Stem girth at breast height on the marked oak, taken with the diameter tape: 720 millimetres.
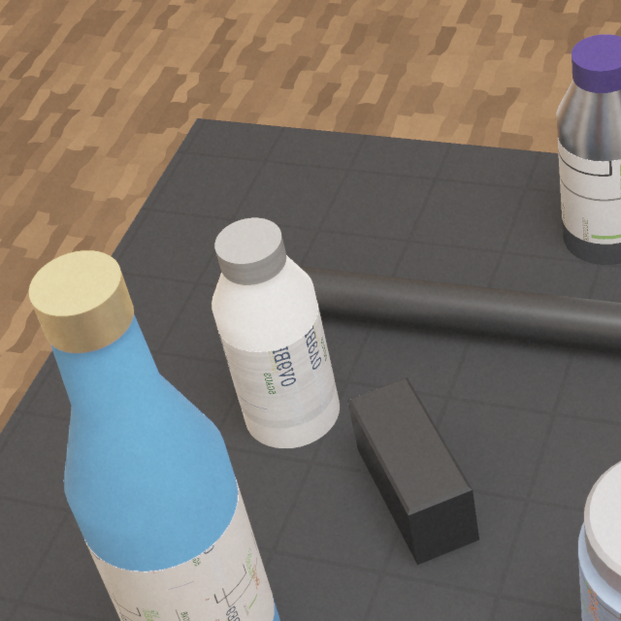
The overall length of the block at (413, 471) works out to 82 millimetres.
